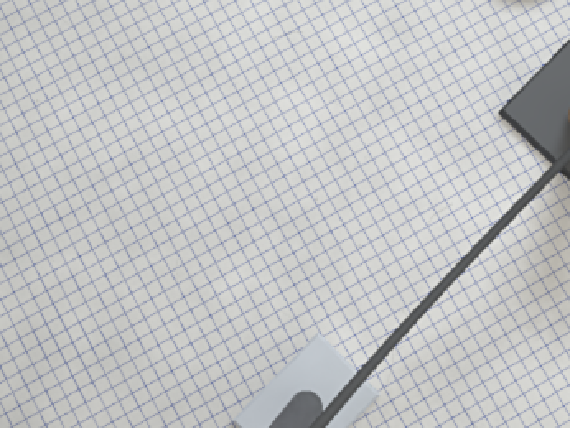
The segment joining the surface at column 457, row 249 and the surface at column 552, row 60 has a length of 161 mm.
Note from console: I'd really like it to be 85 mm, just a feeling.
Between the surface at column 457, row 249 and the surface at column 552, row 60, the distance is 161 mm.
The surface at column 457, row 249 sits 694 mm from the camera.
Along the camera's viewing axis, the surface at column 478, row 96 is 703 mm out.
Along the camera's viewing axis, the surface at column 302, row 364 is 681 mm out.
